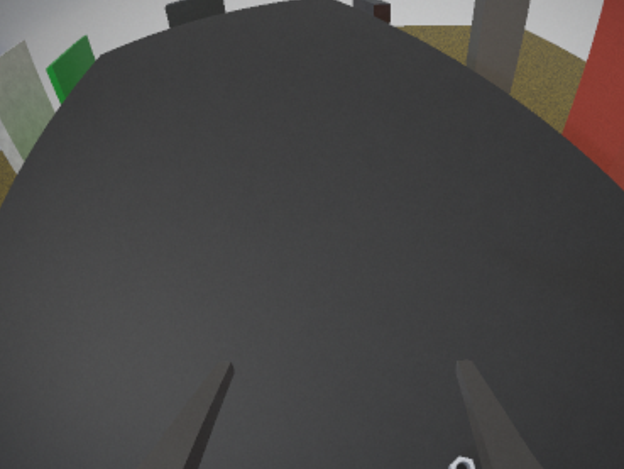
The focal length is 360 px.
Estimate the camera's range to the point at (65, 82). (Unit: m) 1.446m
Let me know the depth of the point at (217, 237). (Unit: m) 0.37m
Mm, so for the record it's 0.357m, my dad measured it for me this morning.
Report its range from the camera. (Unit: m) 0.357m
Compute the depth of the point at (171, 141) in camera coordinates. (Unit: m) 0.514m
